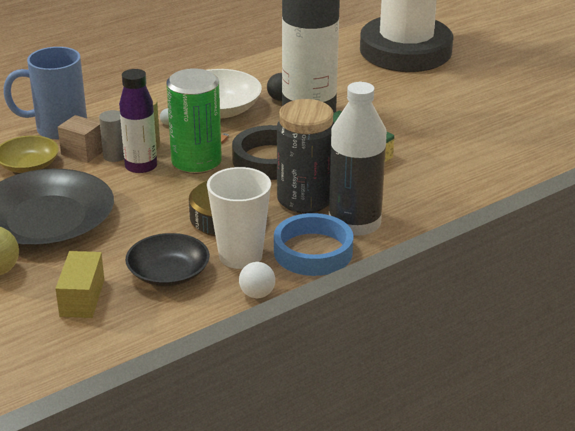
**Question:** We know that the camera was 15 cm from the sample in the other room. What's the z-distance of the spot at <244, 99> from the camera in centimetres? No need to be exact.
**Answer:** It's 161 cm away.

